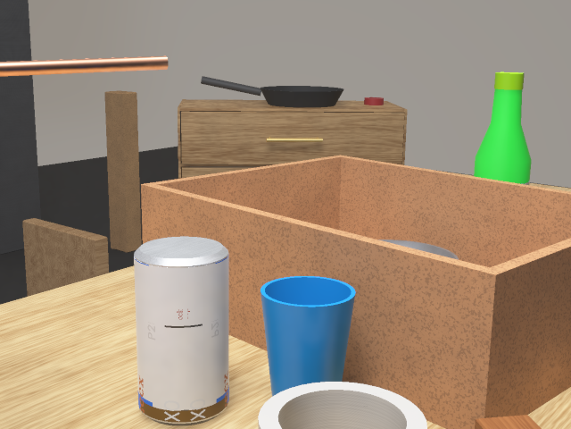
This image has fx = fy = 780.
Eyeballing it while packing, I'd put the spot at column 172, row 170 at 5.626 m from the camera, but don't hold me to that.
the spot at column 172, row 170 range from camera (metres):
5.491
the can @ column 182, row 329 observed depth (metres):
0.524
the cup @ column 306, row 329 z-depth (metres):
0.525
